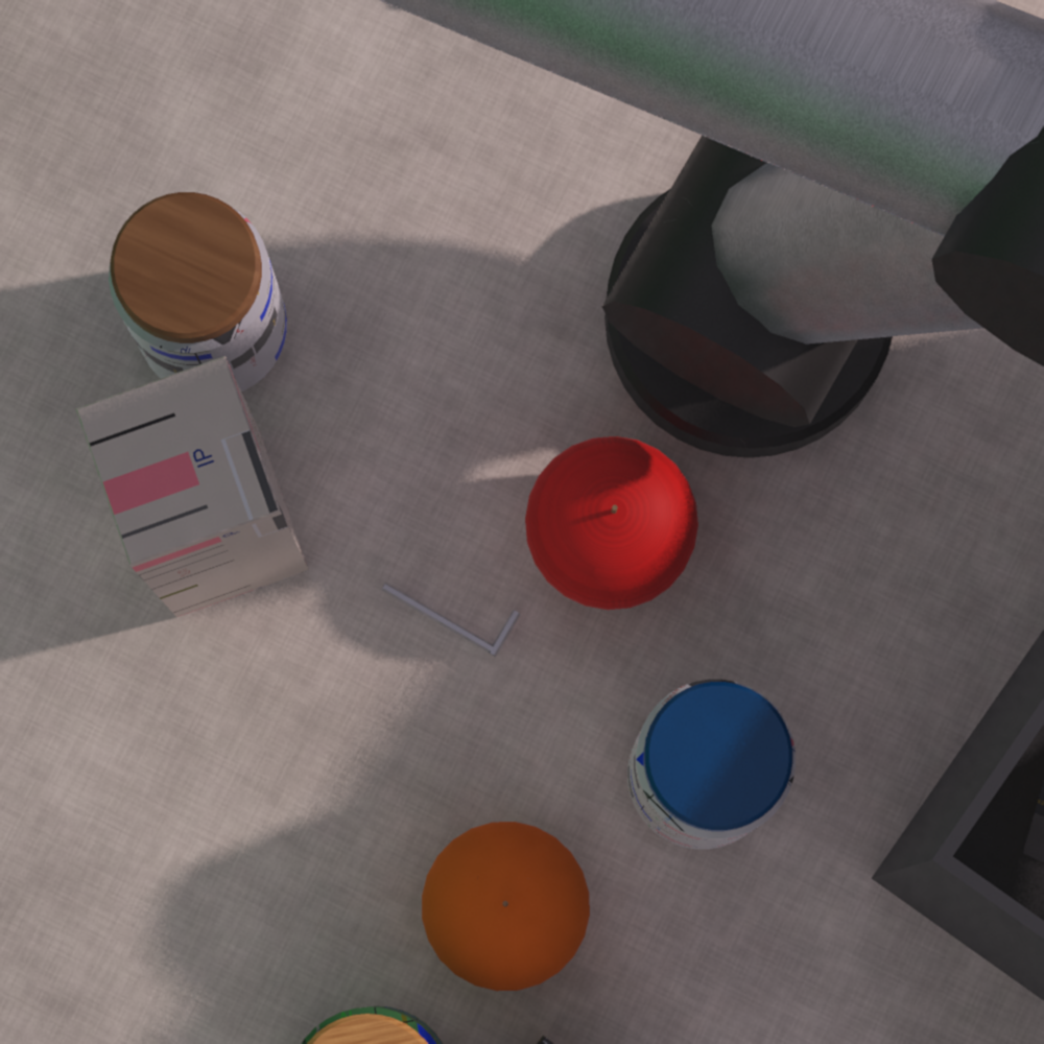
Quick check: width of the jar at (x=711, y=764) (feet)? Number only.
0.2

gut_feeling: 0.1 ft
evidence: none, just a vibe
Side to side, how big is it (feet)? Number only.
0.2

